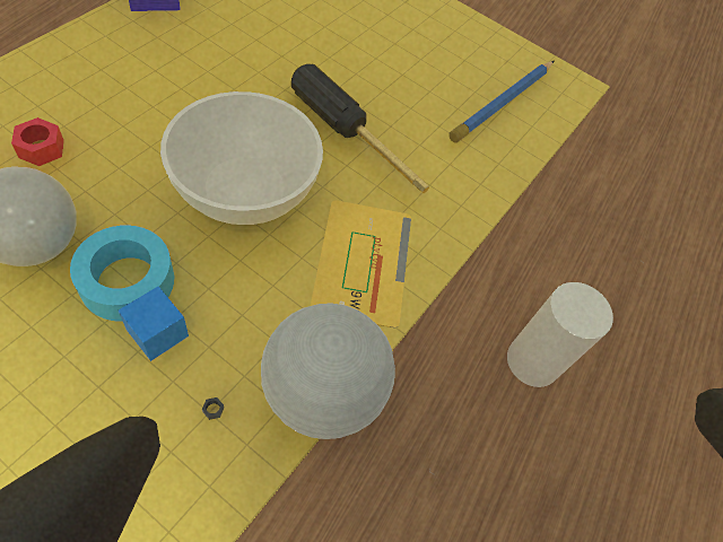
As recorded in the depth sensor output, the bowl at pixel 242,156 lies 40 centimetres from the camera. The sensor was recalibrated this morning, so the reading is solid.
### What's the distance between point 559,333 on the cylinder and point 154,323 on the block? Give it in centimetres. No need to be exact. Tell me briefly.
21 centimetres

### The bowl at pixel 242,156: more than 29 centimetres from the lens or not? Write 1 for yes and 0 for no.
1

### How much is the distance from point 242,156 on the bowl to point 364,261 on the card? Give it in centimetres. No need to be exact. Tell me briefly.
Straight line: 11 centimetres.

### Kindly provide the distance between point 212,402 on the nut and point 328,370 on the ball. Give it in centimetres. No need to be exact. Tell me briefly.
Straight line: 8 centimetres.

